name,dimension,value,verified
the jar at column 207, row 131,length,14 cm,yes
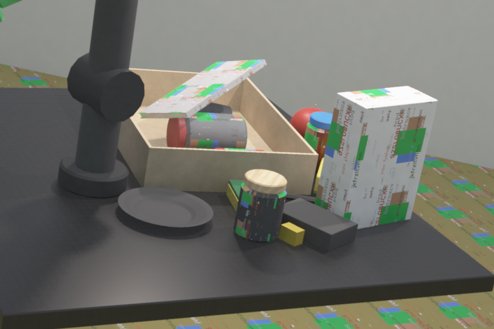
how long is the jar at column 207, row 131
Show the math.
Physical size = 14.0 cm, as given
So the length is 14.0 cm.
